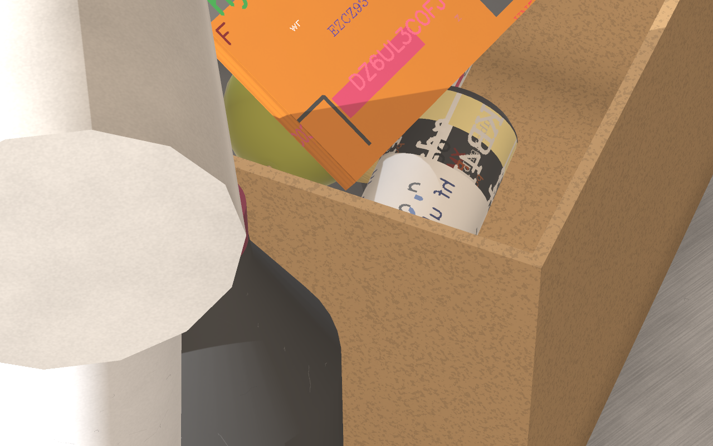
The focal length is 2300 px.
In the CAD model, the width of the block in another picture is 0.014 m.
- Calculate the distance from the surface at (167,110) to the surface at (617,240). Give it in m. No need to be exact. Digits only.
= 0.49
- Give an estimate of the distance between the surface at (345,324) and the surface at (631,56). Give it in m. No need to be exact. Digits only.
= 0.32
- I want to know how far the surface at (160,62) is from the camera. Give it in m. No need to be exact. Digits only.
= 0.51
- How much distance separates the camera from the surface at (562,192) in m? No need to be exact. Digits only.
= 1.14
